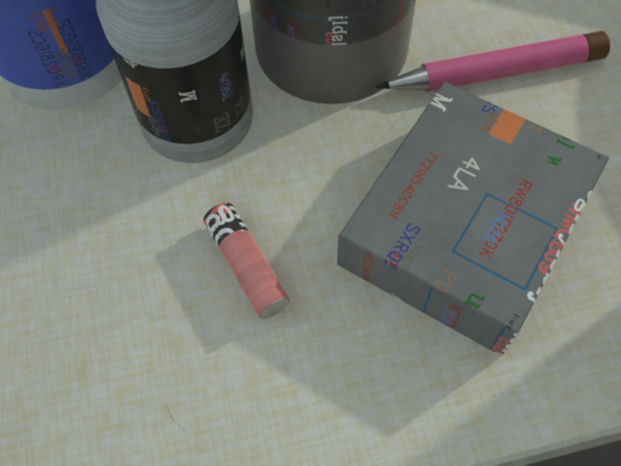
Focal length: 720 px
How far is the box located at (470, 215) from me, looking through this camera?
roughly 27.8cm
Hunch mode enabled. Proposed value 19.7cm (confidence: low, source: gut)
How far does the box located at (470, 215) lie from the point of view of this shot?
roughly 27.8cm
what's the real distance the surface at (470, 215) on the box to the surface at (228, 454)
roughly 12.8cm
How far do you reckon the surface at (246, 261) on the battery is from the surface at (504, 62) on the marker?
roughly 15.4cm
